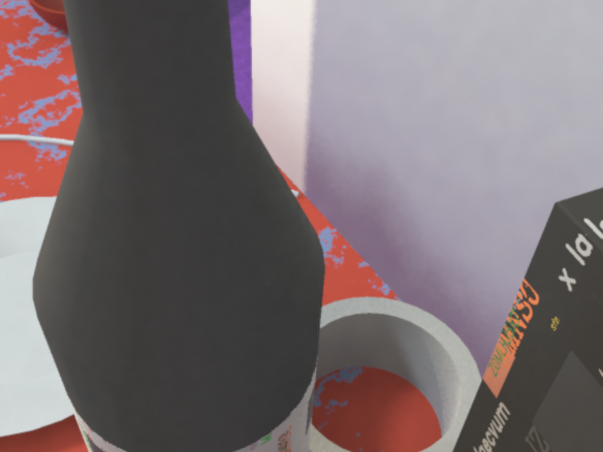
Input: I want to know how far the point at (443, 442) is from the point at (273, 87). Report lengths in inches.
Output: 33.9 inches
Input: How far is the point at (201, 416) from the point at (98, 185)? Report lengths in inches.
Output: 2.5 inches
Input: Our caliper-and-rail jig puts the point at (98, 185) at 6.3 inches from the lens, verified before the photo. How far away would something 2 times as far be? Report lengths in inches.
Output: 12.6 inches
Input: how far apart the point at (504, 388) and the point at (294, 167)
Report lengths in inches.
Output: 40 inches
